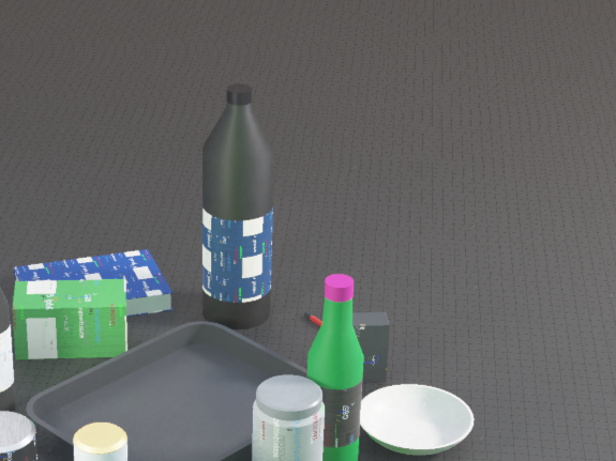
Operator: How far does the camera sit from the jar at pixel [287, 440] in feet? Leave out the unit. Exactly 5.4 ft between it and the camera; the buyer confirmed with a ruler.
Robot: 5.4
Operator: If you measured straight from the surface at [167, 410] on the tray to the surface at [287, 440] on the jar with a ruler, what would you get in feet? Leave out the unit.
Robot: 0.8
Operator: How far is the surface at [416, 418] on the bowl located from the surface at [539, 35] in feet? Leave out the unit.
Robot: 4.3
